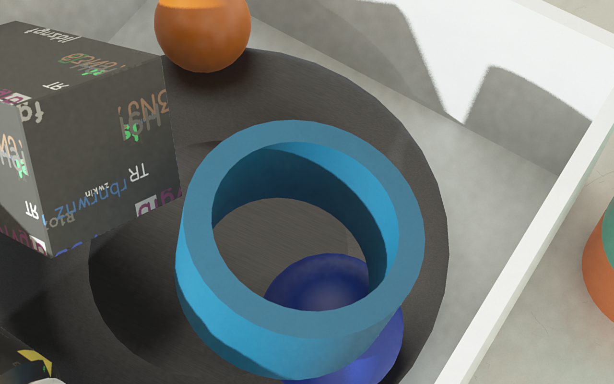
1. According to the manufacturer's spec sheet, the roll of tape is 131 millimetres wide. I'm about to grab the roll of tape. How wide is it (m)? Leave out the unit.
0.131
